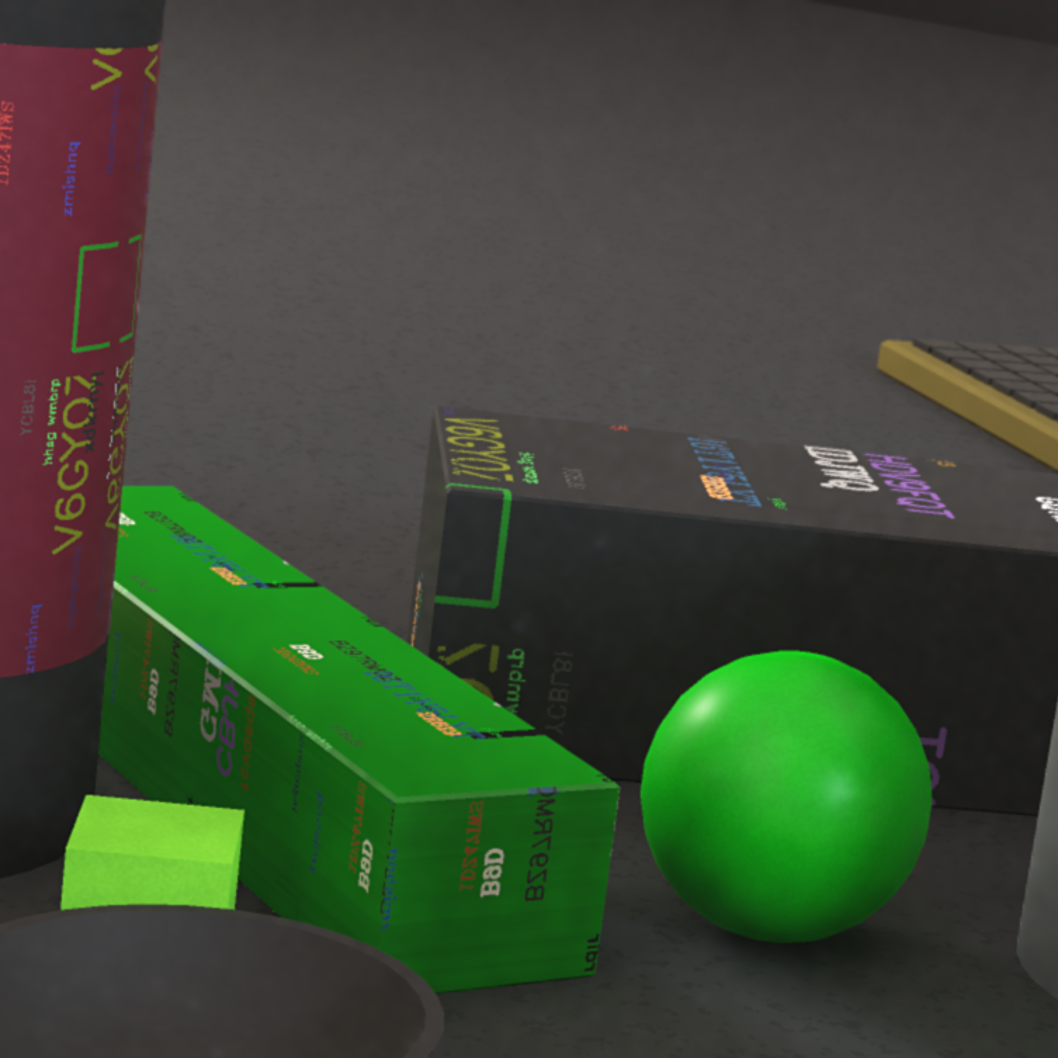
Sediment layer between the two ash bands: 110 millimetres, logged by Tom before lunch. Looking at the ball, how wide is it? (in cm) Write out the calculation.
Depth ≈ 58.1 cm
Endpoints: (683, 899), (889, 694)
Size in pixels = √((889 − 683)² + (899 − 694)²) = 291 px
Focal length ≈ 3030 px
True size = depth × size in pixels ÷ focal length = 58.1 × 291 ÷ 3030 = 5.6 cm
